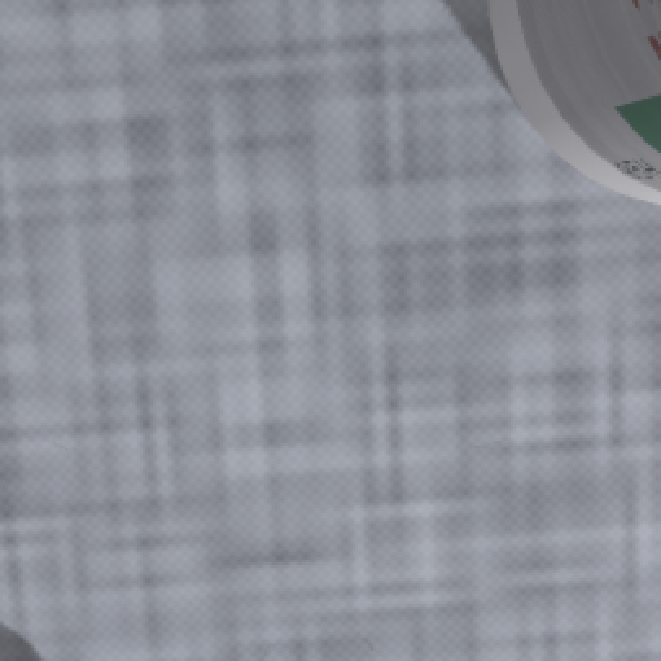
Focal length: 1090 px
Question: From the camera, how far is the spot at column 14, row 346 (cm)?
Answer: 16.6

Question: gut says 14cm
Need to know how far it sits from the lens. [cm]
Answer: 16.6

